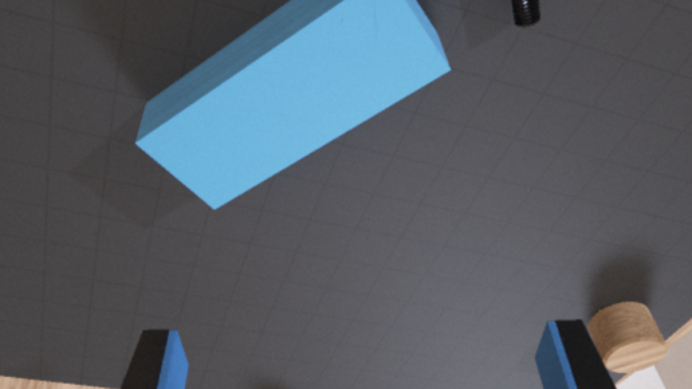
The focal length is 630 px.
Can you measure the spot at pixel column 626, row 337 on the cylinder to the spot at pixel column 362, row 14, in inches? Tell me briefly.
They're about 8.2 in apart.
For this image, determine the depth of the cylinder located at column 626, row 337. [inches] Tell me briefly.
Roughly 11.5 in.
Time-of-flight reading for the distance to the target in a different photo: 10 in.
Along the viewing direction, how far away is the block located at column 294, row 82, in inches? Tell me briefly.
The depth is 7.2 in.
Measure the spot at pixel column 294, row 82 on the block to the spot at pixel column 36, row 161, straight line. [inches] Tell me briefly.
About 4.2 in apart.
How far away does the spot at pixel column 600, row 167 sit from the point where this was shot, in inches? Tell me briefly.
9.6 in from the camera.
